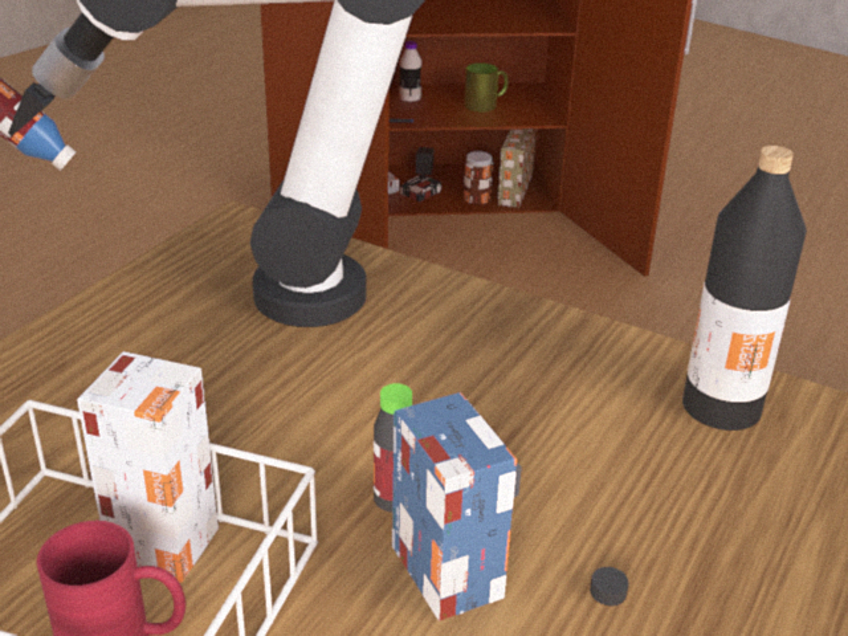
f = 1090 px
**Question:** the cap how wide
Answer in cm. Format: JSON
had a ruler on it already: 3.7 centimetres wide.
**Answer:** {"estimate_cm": 3.7}

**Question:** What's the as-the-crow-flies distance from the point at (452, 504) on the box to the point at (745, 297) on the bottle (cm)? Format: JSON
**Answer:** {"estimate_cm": 48}

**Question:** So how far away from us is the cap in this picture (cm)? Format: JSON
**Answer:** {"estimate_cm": 115.1}

